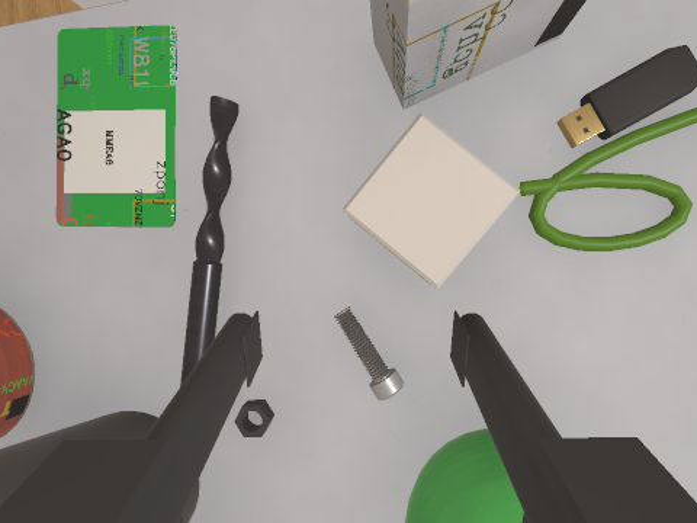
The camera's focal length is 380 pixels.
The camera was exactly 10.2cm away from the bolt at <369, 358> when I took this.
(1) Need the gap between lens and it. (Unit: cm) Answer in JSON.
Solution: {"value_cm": 10.2}
